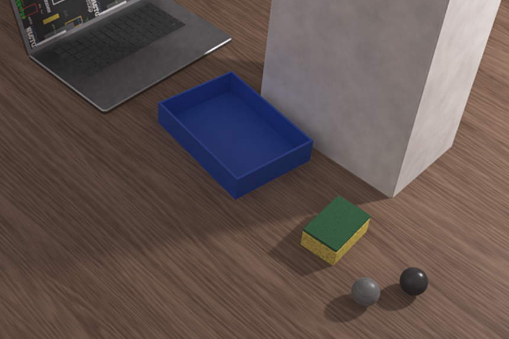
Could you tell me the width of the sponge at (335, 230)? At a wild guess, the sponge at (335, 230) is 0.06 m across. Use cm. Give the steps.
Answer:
Distance from the camera ≈ 129.1 cm
Endpoints: (319, 213), (351, 245)
Apparent size = √((351 - 319)² + (245 - 213)²) = 45 px
Focal length ≈ 810 px
Physical size = distance from the camera · apparent size / focal length = 129.1 · 45 / 810 = 7.2 cm
